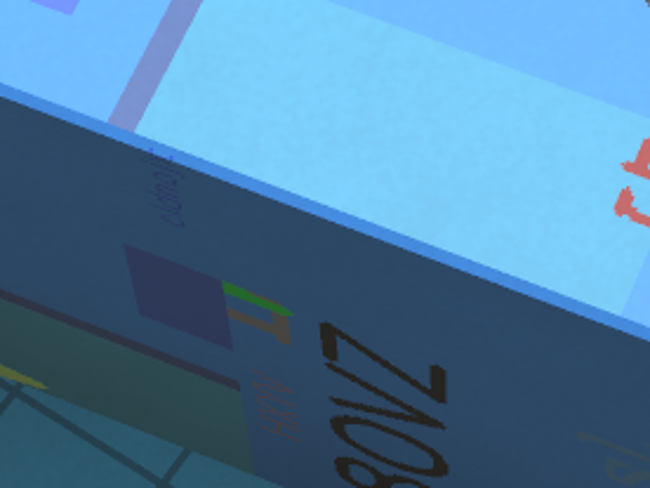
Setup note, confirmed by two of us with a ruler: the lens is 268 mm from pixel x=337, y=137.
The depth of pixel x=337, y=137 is 268 mm.
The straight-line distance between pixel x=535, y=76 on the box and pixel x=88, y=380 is 74 mm.
